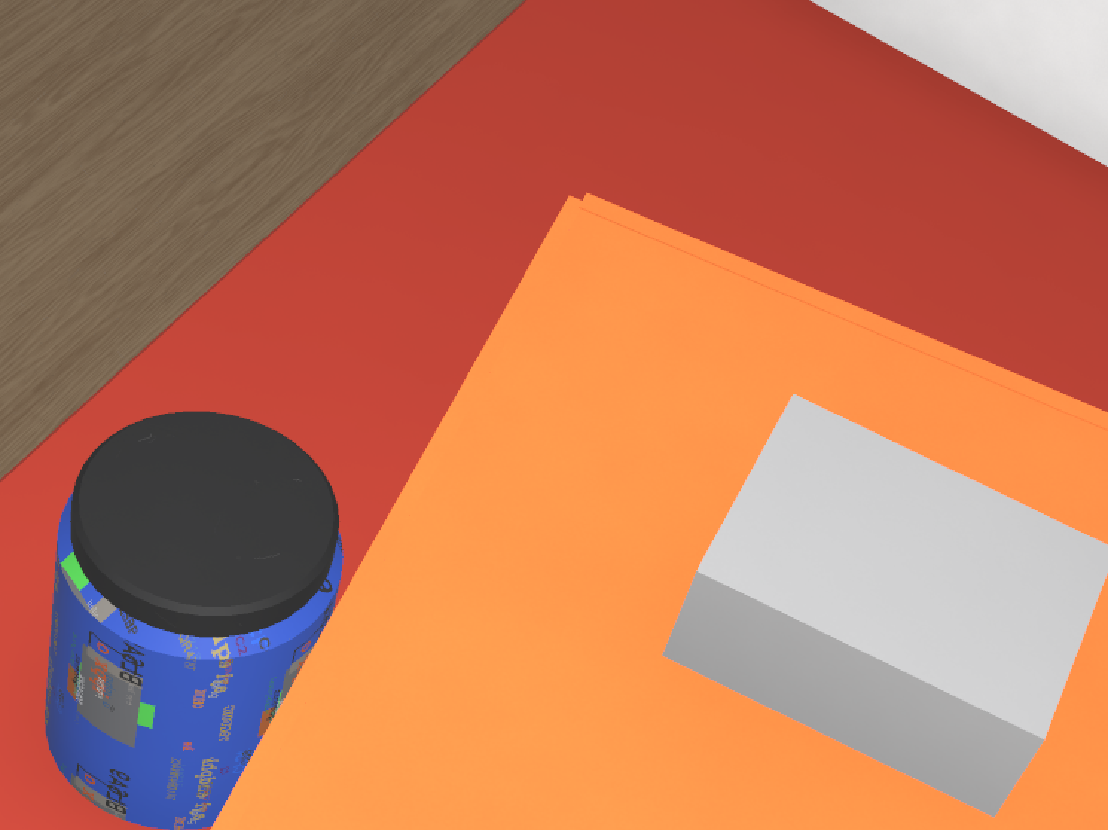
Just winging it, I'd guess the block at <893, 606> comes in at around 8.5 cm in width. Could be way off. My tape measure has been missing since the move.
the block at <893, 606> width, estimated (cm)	7.7
